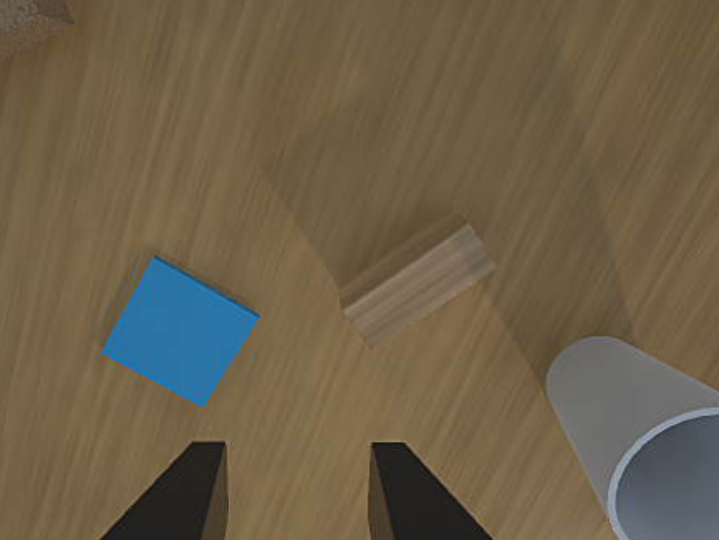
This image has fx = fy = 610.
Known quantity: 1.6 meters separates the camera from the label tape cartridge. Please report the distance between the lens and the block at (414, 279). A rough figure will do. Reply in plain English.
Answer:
I'd estimate 0.27 meters.
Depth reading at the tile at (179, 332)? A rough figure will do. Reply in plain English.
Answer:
Approximately 0.3 meters.
